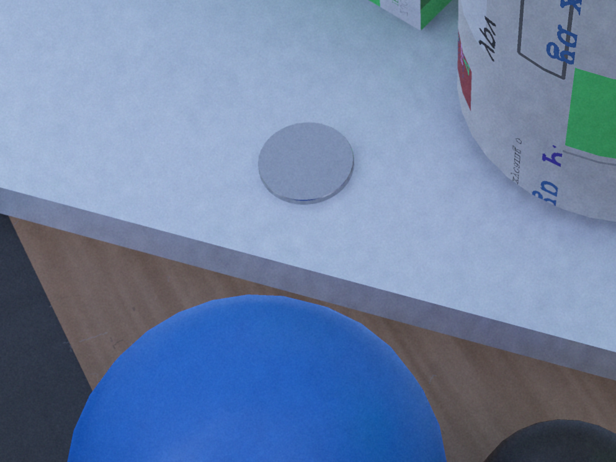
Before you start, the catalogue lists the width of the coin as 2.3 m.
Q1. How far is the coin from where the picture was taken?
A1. 32.9 cm

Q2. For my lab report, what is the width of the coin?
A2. Roughly 2.3 cm. The 2.3 m figure must have the wrong number or unit.

